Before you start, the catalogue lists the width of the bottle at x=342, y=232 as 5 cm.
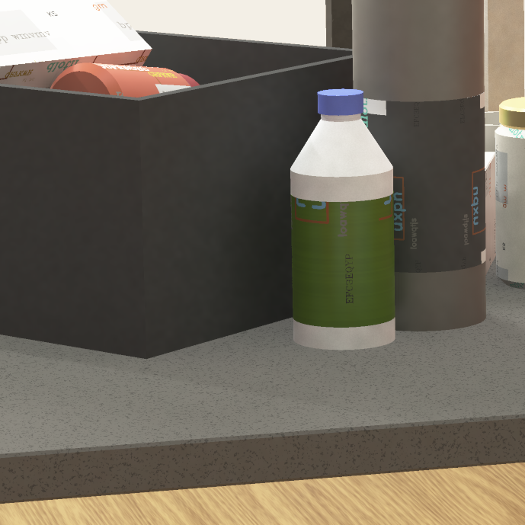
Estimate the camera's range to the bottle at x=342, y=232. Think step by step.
True size = 5.0 cm, as given
Endpoints: (291, 220), (393, 218)
Apparent size = √((393 - 291)² + (220 - 218)²) = 102 px
Focal length ≈ 3400 px
Distance from the camera = focal length × true size / apparent size = 3400 × 5.0 / 102 = 166.7 cm
